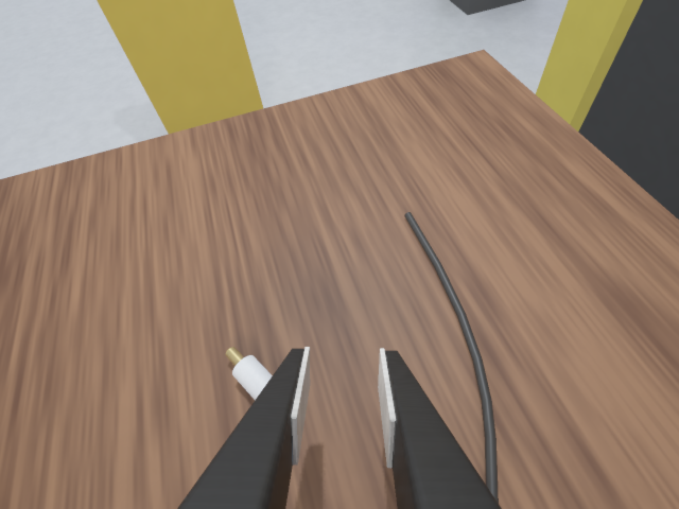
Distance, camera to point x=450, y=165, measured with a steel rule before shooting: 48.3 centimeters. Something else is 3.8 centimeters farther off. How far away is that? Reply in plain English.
That comes to 52.1 centimeters.
